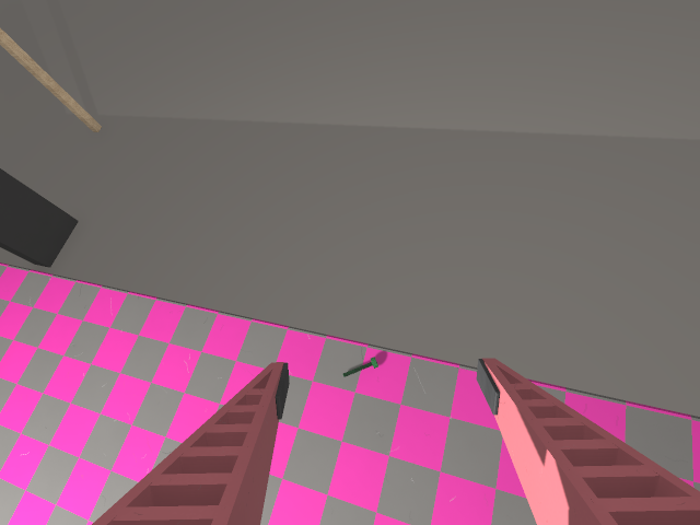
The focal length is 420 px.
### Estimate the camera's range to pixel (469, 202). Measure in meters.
Close to 1.461 m.

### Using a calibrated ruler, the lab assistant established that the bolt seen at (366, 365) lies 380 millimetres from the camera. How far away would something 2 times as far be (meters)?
It works out to 0.76 m.

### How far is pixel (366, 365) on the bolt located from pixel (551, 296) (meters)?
1.054 m

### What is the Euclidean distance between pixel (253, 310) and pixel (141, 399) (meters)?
I get 1.064 m.

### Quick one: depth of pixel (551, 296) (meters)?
The depth is 1.258 m.

